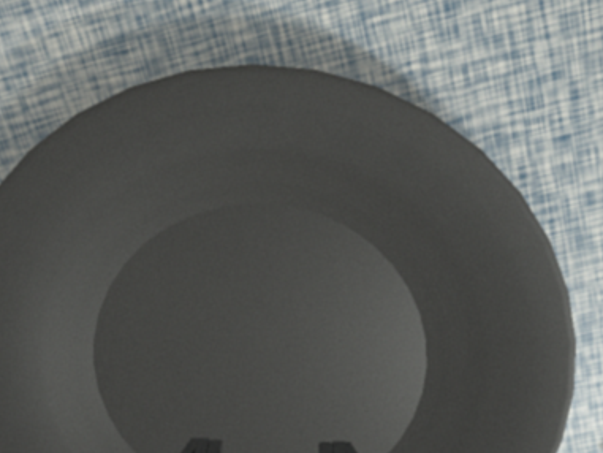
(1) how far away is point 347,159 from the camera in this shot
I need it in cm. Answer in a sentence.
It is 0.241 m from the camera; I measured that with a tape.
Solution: That's 24.1 cm.
